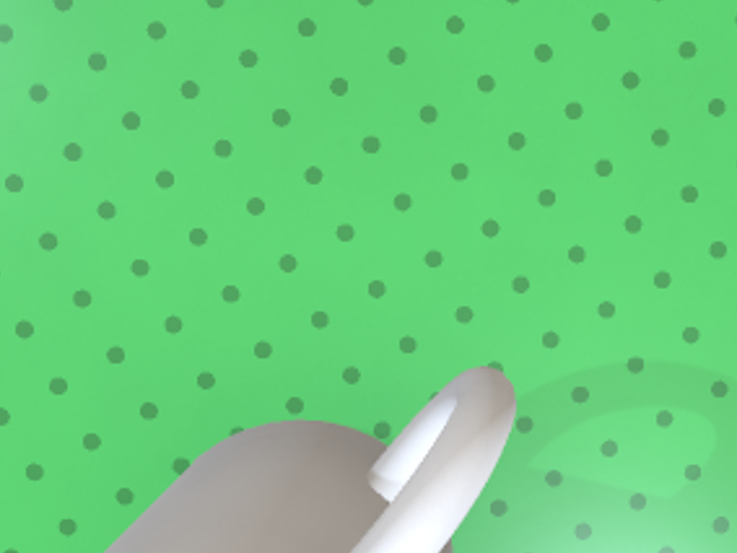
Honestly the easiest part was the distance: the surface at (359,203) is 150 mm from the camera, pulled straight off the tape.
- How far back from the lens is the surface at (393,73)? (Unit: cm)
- The camera is 14.6 cm from the surface at (393,73).
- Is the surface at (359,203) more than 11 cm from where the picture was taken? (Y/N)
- Y
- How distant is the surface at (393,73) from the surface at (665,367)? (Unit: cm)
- I get 7 cm.
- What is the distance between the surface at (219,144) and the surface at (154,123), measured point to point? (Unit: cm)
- 1.1 cm
